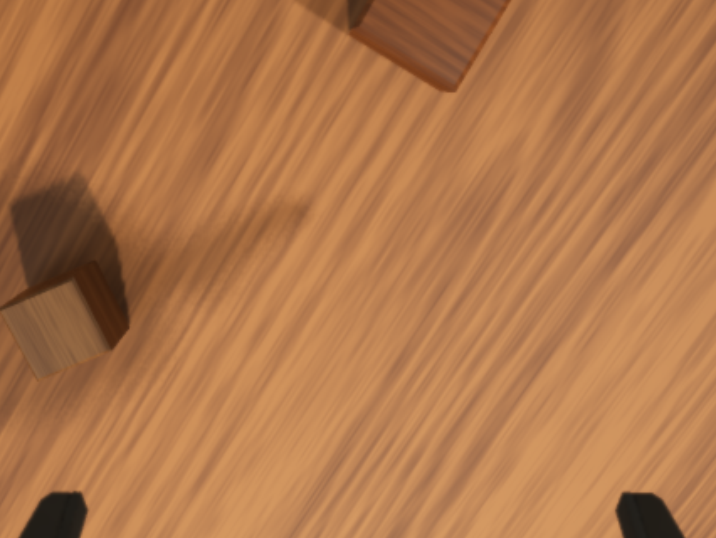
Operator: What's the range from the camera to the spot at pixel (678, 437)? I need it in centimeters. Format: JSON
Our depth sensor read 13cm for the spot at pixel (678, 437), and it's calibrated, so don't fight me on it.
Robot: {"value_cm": 13}
